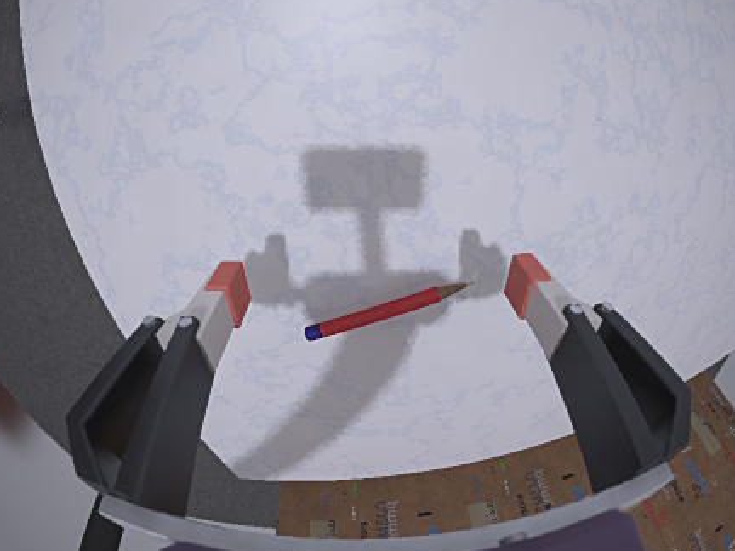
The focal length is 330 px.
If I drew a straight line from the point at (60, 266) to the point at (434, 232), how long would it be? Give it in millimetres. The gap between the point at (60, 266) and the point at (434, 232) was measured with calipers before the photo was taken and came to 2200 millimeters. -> 2200 millimeters
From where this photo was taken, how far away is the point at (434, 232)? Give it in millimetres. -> 228 millimeters
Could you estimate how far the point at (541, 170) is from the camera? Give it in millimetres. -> 205 millimeters
